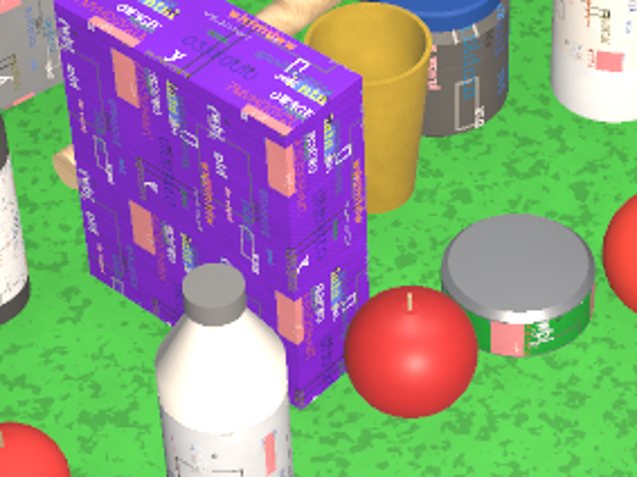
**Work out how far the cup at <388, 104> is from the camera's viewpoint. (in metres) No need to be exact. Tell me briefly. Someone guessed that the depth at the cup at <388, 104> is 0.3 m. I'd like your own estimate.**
The distance between the lens and the cup at <388, 104> is 1.5 m.

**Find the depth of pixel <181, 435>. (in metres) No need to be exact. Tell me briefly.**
The camera sees pixel <181, 435> at a depth of 1.3 m.

